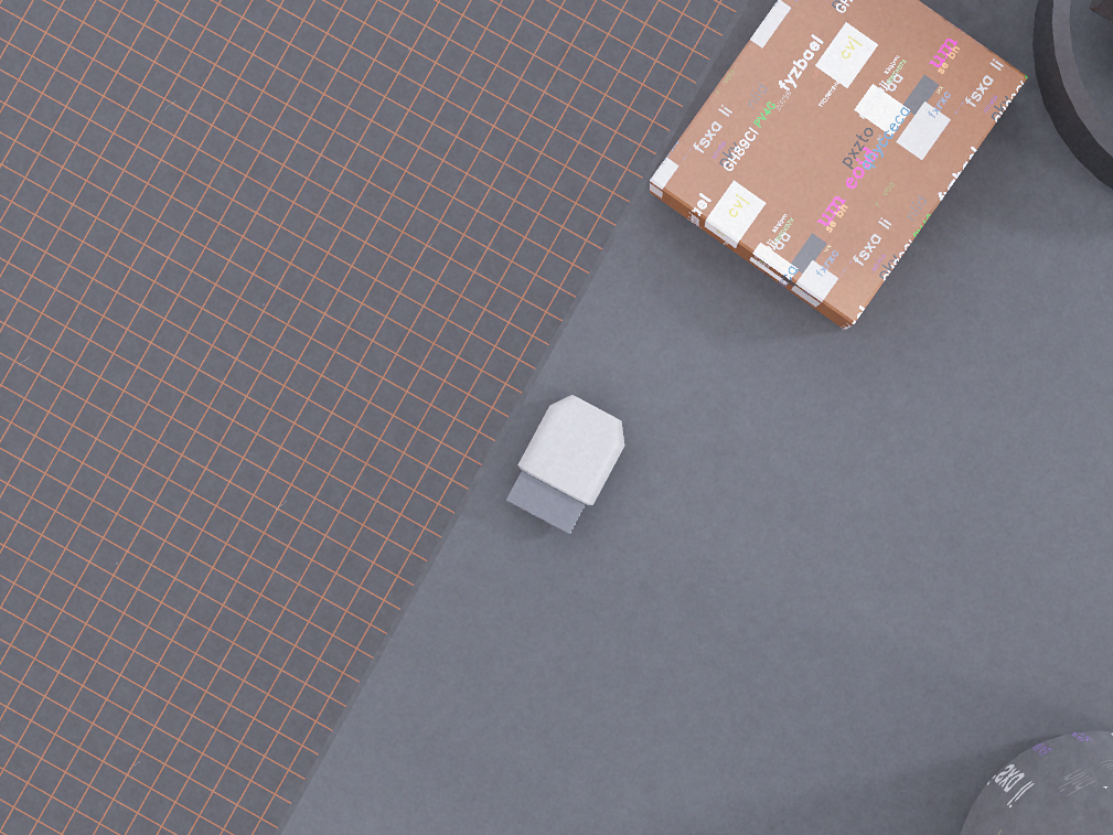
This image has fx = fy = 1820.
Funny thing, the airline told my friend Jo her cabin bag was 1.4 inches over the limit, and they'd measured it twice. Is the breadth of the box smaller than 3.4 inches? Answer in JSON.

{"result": true}

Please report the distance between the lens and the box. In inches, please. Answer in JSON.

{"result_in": 20.6}

